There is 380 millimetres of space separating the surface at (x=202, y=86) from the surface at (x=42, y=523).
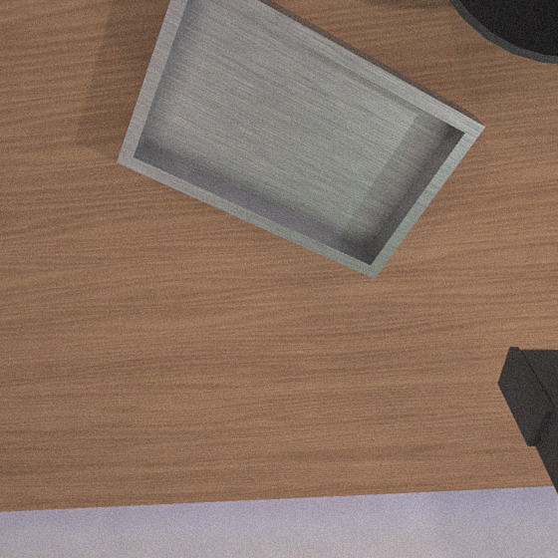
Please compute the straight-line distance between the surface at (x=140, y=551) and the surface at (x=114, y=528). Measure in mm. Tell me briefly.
I get 33 millimetres.
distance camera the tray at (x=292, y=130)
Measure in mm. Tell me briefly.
219 millimetres.
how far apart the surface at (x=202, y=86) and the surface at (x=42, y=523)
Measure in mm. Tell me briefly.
I get 380 millimetres.
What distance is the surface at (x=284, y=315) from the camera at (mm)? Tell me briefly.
277 millimetres.
